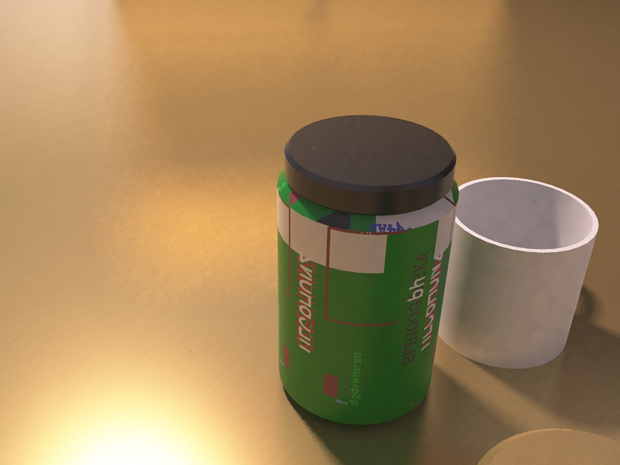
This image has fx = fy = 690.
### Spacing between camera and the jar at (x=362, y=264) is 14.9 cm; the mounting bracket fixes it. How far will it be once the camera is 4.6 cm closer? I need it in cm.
10.3 cm

